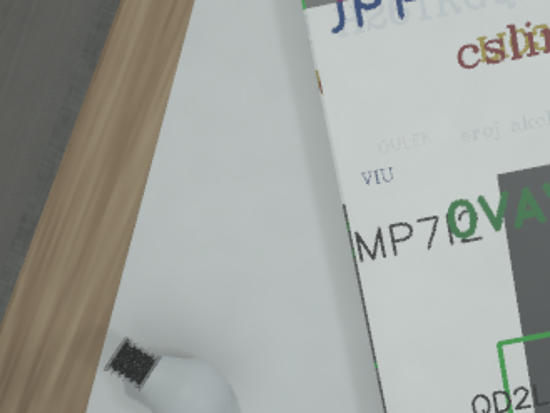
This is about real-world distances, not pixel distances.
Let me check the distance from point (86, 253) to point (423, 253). 4.7 inches
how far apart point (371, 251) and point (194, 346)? 2.9 inches
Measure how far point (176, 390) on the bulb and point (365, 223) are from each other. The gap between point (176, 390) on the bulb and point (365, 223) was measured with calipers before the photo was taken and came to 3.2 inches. 3.2 inches
